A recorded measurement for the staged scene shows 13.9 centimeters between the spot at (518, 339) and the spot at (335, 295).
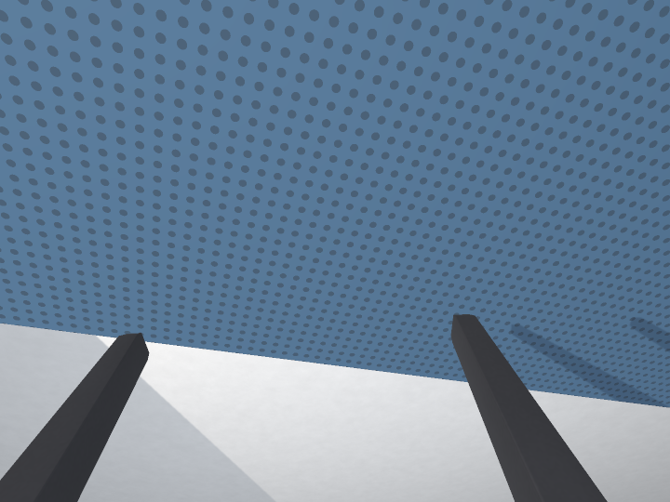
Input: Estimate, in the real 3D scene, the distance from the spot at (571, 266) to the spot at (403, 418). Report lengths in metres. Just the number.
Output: 1.662
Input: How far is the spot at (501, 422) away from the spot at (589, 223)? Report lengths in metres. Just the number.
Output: 0.198
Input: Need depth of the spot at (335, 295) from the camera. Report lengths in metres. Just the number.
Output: 0.242
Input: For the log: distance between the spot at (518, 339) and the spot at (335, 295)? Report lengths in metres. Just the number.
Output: 0.139
